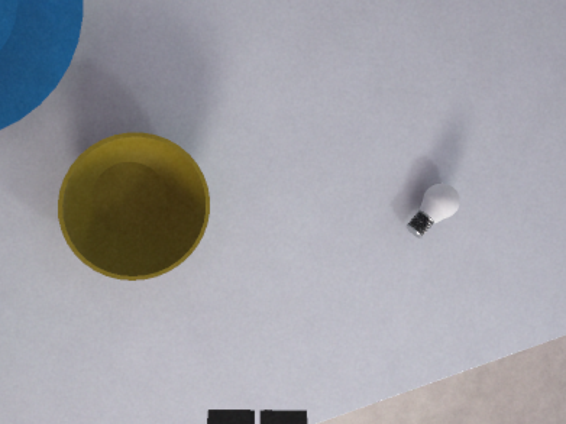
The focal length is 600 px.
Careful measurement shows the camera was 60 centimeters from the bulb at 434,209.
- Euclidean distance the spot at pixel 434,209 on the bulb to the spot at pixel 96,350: 34.9 centimeters
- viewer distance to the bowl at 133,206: 51.5 centimeters
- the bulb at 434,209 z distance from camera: 60 centimeters
